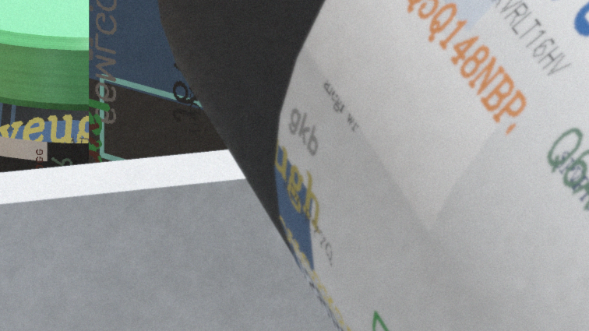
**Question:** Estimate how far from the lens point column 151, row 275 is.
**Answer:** It's about 450 mm away.

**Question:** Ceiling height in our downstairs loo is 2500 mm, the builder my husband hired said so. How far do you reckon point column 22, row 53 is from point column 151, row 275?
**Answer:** Approximately 137 mm.

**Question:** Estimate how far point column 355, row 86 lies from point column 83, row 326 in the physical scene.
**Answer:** ~139 mm

